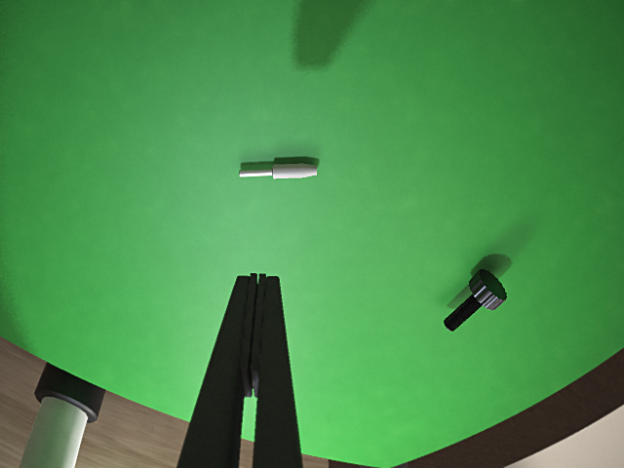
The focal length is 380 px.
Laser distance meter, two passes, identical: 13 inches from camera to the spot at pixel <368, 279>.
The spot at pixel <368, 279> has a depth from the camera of 13 inches.
